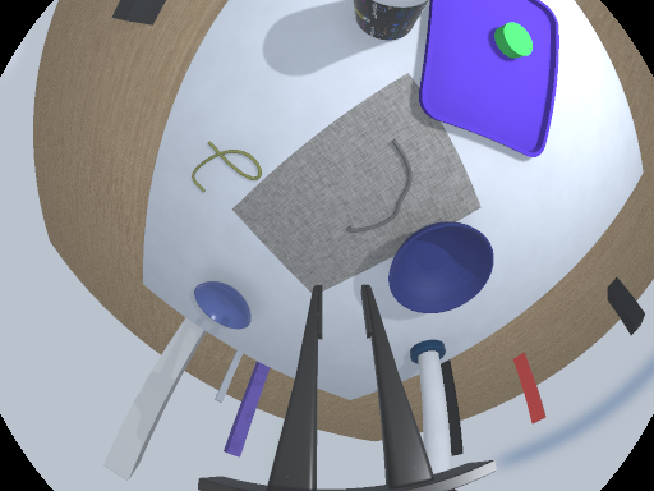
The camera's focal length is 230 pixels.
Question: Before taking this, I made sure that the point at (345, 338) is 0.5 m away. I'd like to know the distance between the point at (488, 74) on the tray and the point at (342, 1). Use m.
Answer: 0.212 m

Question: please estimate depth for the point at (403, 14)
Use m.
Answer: 0.122 m

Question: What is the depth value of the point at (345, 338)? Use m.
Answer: 0.5 m

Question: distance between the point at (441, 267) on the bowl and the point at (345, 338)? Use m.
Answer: 0.274 m

